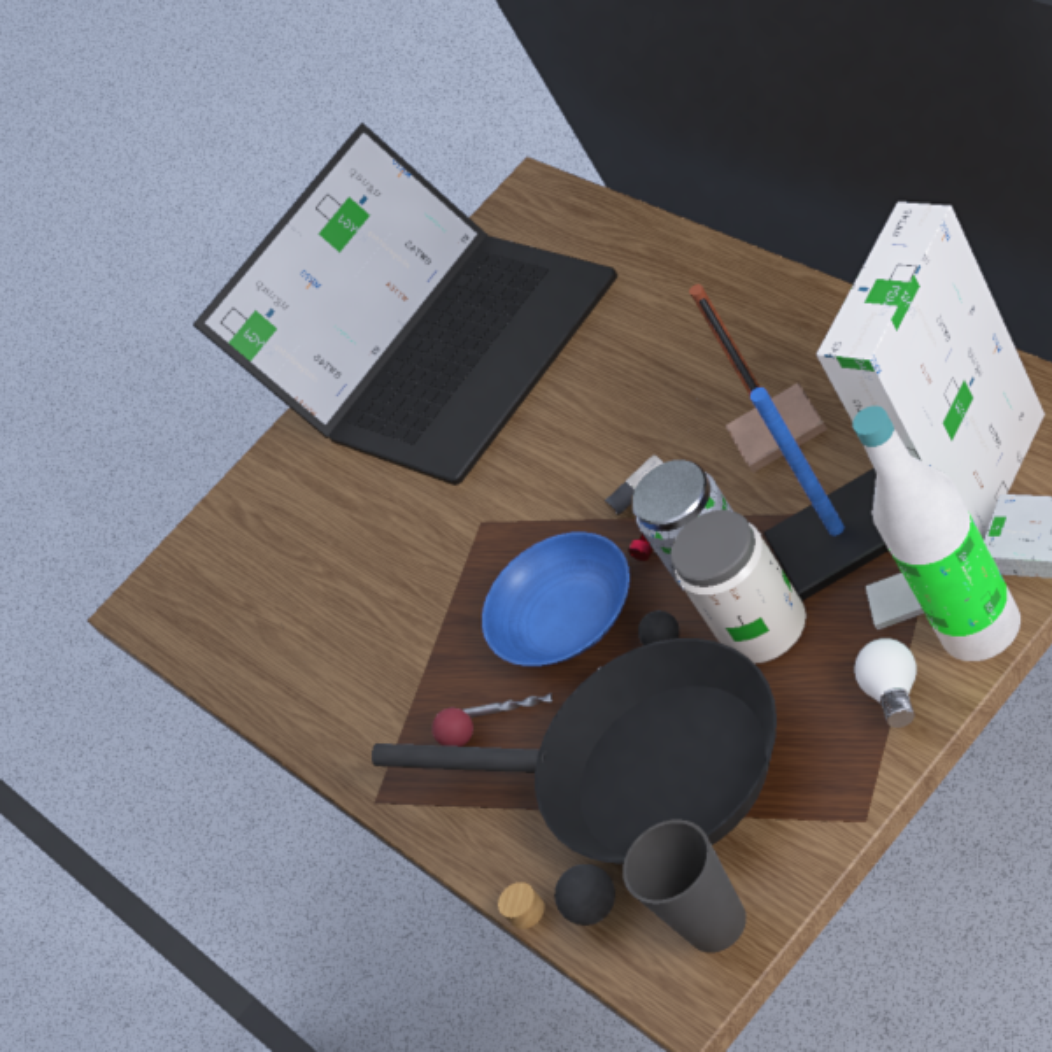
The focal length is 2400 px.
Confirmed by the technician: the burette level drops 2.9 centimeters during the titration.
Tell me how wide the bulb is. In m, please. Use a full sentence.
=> Measured across, the bulb comes to 0.05 m.
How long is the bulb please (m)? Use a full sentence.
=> The true length of the bulb, not its pixel size, is 0.07 m.
